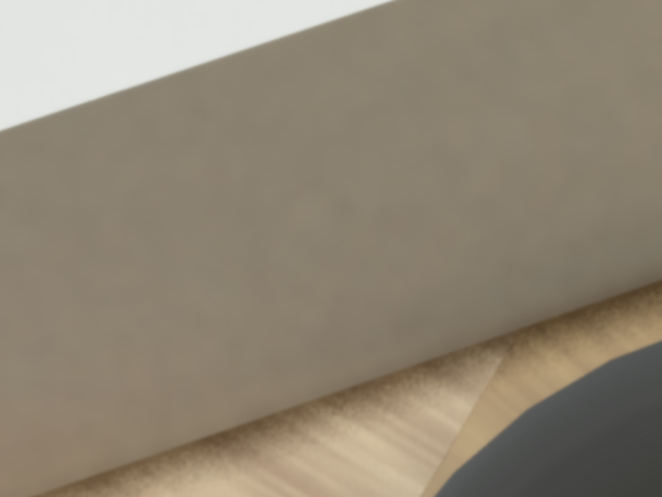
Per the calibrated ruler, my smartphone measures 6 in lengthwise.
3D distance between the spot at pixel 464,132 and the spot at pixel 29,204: 2 in.
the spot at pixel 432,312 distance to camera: 15 in.
